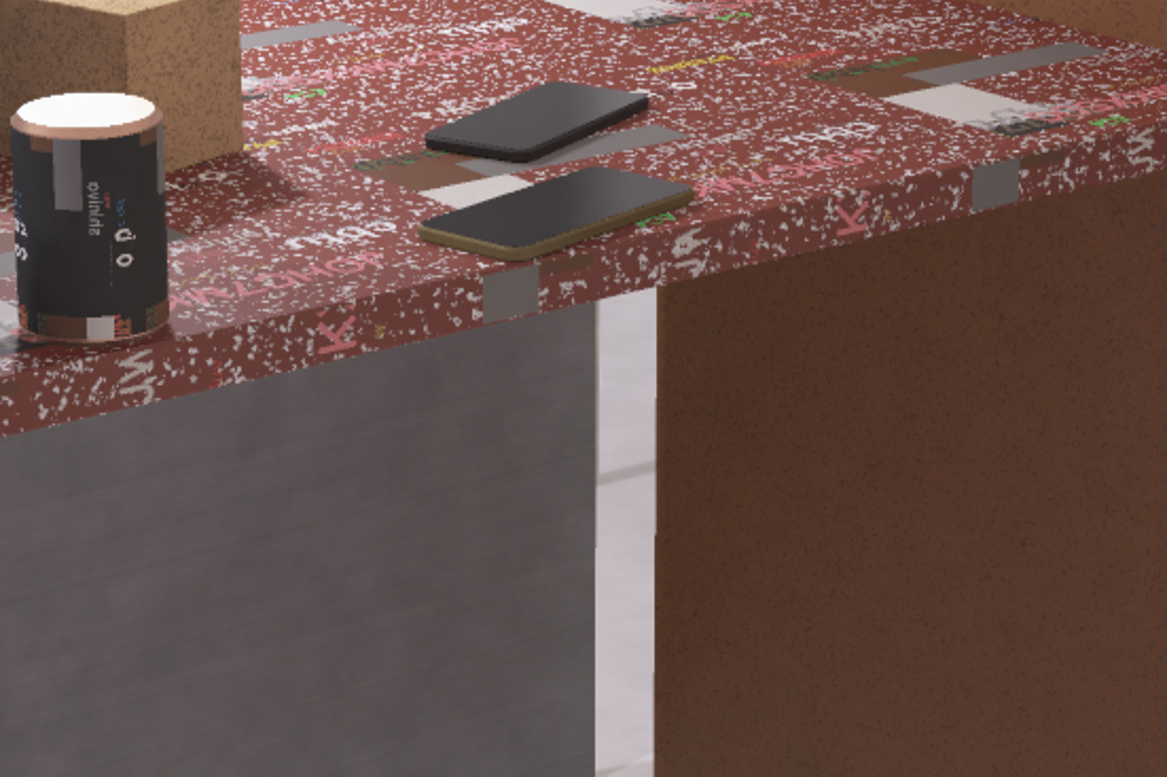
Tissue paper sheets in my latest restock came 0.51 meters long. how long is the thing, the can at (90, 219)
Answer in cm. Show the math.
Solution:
Distance ≈ 168.6 cm
Endpoints: (86, 93), (93, 345)
Span in the image = √((93 - 86)² + (345 - 93)²) = 252 px
Focal length ≈ 3480 px
Actual span = distance × span in the image / focal length = 168.6 × 252 / 3480 = 12.2 cm
